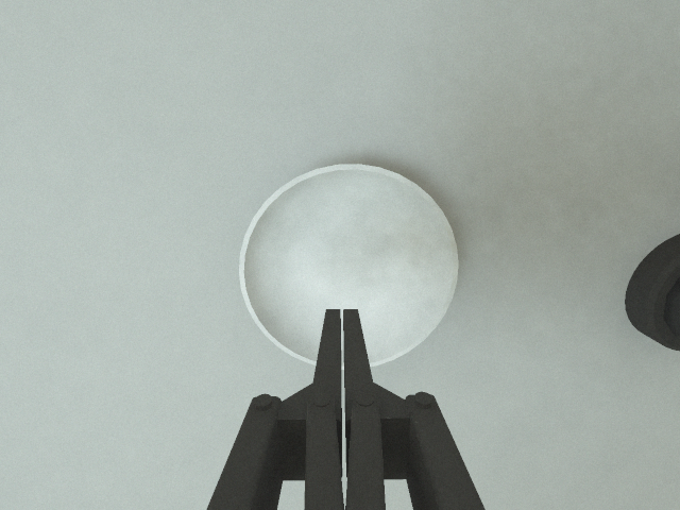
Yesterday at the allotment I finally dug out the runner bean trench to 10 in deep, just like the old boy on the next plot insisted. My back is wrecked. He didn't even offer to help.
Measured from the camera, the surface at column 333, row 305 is 9.4 in away.
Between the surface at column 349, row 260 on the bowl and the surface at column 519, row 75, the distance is 6.1 in.
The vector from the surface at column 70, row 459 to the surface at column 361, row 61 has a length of 15 in.
